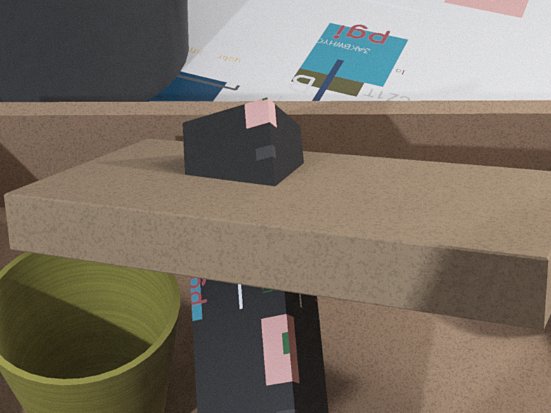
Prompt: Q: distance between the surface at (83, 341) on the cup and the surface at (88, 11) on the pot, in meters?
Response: Close to 0.231 m.

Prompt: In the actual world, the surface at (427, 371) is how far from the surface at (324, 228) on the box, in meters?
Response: Looks like 0.169 m.

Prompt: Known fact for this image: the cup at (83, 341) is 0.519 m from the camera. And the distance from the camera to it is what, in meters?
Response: Depth: 0.519 m.

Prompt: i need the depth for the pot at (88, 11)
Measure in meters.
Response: Depth: 0.653 m.

